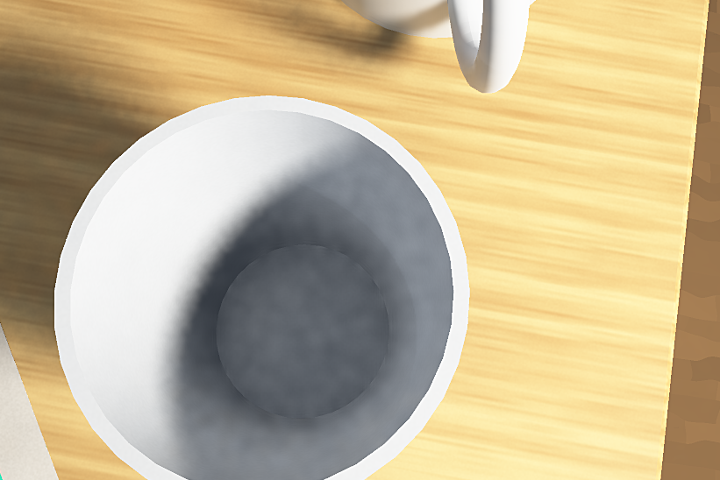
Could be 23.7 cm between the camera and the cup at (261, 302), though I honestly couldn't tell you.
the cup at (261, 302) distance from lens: 24.3 cm.
